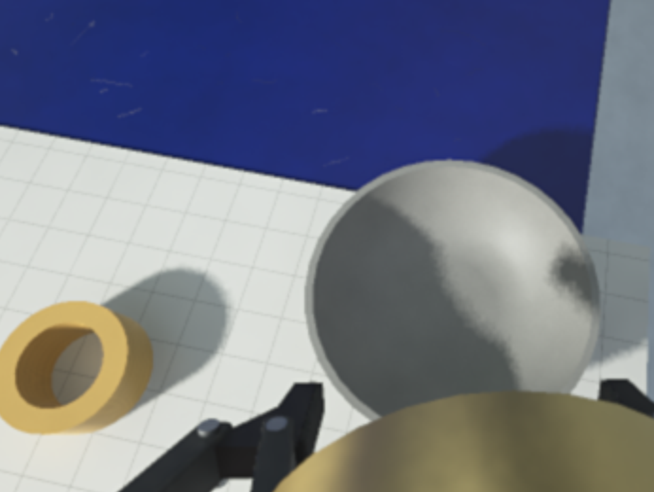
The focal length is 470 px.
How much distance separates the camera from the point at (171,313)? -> 0.221 m
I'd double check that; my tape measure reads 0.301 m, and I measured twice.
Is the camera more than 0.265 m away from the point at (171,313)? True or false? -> true
